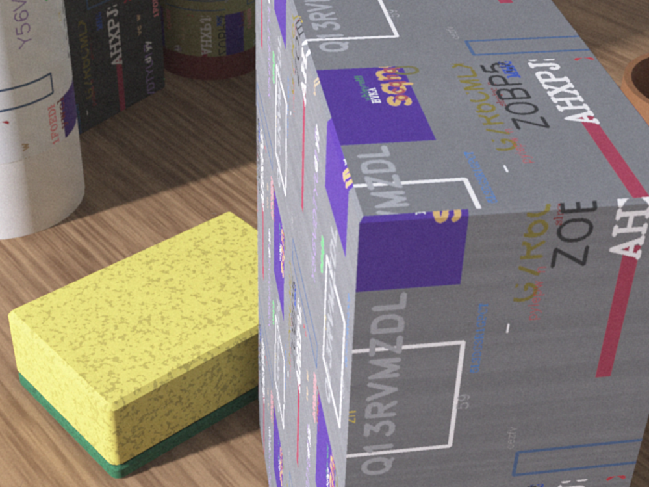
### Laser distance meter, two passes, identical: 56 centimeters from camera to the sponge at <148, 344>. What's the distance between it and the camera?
56 centimeters.

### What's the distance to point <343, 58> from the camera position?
31.2 centimeters.

